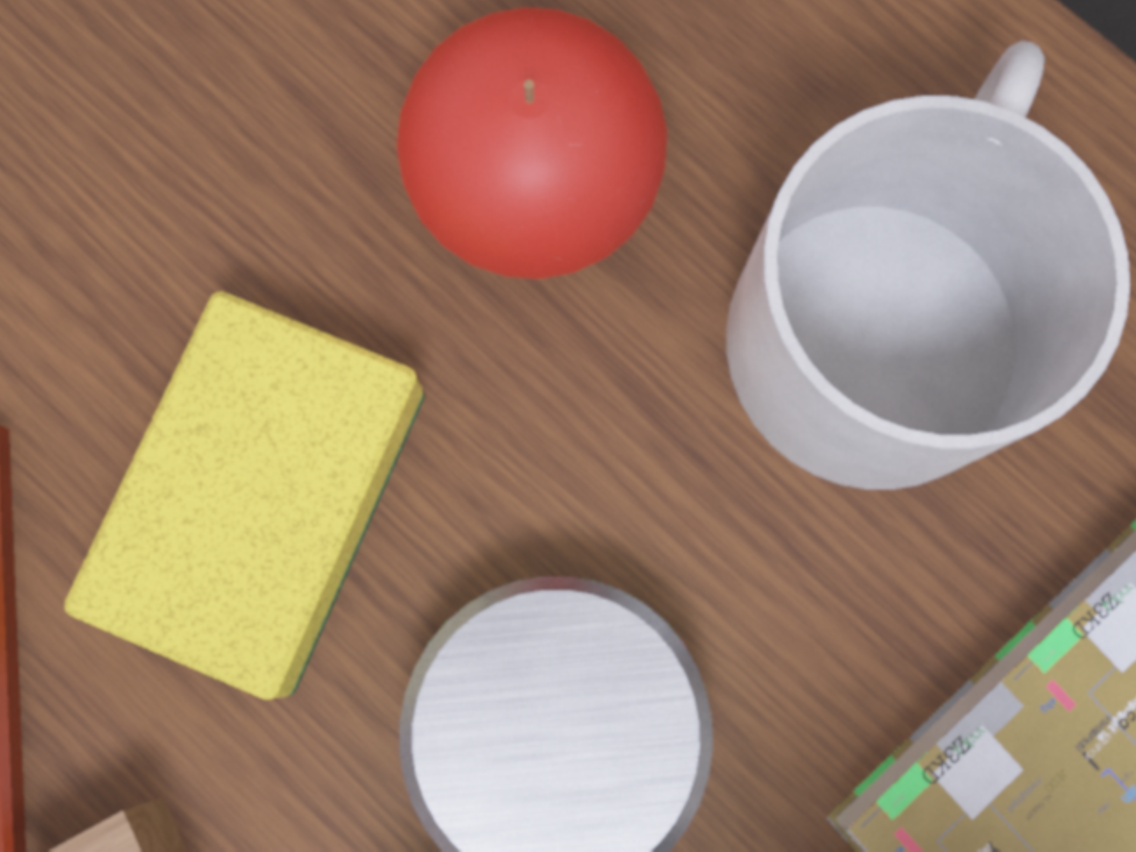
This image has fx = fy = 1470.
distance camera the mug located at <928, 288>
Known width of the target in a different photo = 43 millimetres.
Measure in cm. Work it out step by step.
True size ≈ 11.6 cm
Edges: (731, 371), (1106, 201)
Size in pixels = √((1106 - 731)² + (371 - 201)²) = 412 px
Distance from the camera = focal length · true size / size in pixels = 1470 · 11.6 / 412 = 41.4 cm
